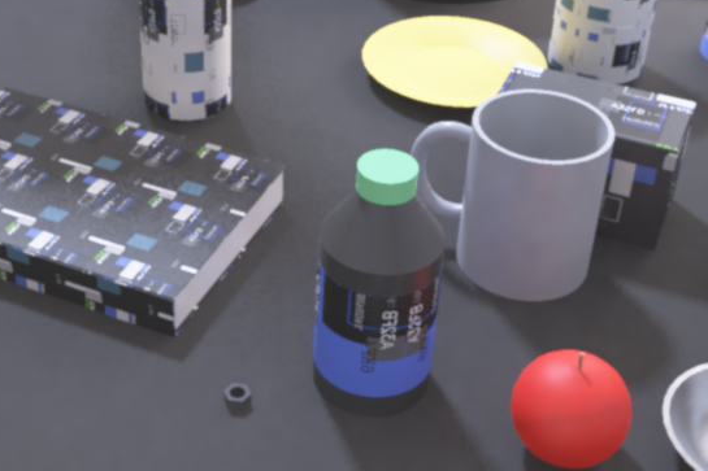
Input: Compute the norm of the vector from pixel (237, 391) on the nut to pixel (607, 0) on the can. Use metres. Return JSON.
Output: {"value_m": 0.435}
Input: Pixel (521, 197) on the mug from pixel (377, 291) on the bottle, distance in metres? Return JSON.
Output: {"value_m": 0.136}
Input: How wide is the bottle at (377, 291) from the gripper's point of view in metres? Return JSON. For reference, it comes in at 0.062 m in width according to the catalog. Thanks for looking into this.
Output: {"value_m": 0.062}
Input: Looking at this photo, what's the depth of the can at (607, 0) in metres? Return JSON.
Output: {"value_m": 0.907}
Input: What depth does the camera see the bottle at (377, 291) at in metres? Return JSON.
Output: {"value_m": 0.607}
